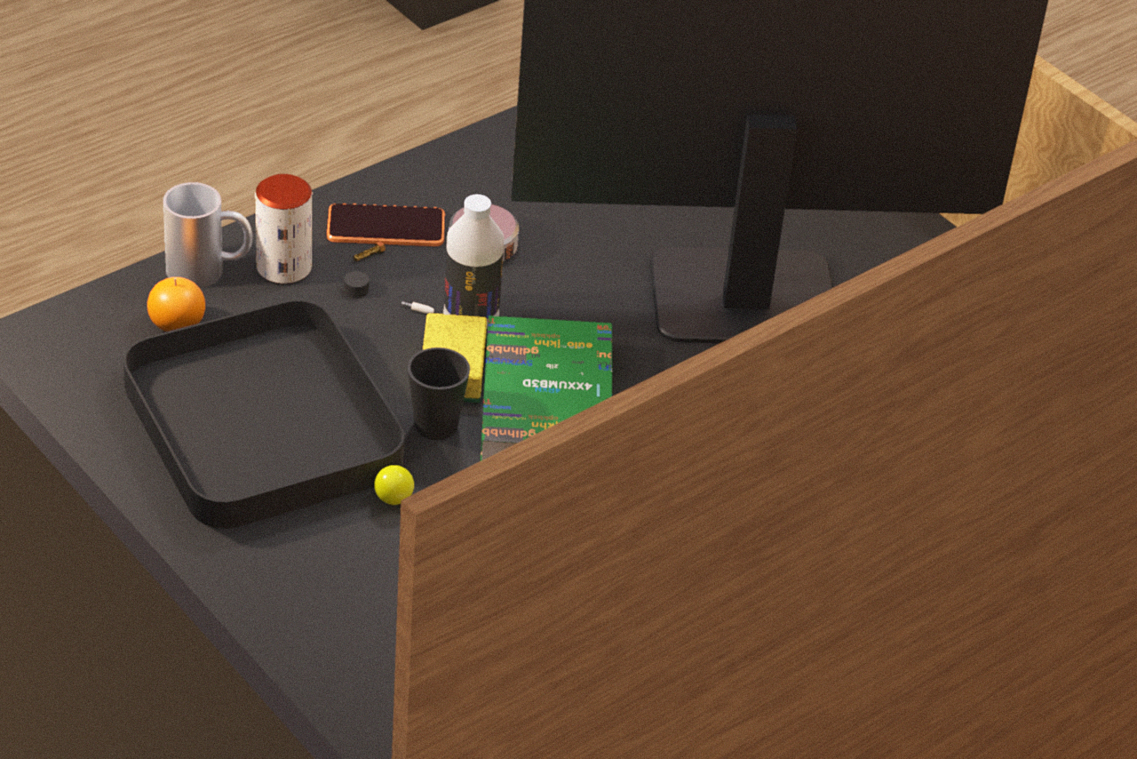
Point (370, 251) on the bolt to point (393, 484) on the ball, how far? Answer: 0.43 m.
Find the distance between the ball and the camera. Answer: 2.92 m.
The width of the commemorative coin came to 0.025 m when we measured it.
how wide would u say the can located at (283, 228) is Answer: 0.06 m.
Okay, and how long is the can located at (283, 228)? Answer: 0.13 m.
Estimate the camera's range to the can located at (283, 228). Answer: 3.15 m.
